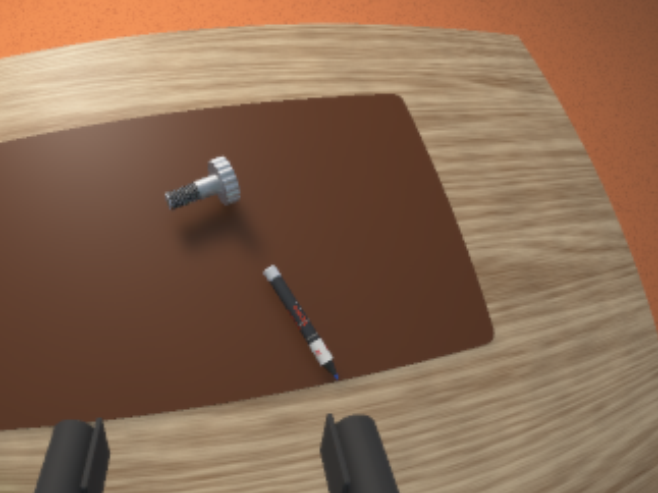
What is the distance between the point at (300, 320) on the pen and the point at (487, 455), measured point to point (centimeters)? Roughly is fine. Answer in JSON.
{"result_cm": 19}
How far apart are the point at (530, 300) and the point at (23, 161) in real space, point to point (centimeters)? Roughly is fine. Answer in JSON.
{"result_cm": 48}
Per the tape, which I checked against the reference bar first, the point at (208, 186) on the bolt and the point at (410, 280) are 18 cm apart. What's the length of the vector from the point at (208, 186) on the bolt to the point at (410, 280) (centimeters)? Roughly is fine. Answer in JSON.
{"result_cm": 18}
